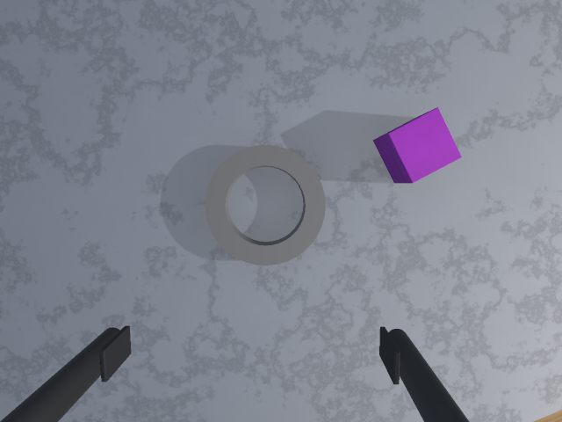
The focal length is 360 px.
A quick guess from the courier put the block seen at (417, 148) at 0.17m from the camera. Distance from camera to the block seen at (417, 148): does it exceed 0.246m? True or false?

True

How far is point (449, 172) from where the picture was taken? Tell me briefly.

Depth: 0.37m.

